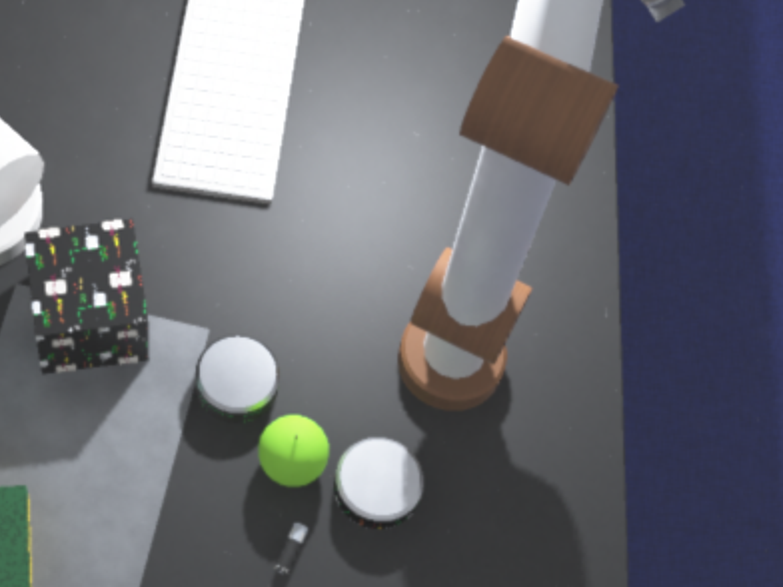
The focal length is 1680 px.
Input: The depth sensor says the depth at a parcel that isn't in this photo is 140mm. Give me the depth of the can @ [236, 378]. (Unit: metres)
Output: 1.68
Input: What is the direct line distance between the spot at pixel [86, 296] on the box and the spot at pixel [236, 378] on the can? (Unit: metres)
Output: 0.17
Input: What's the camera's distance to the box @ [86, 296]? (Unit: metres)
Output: 1.66
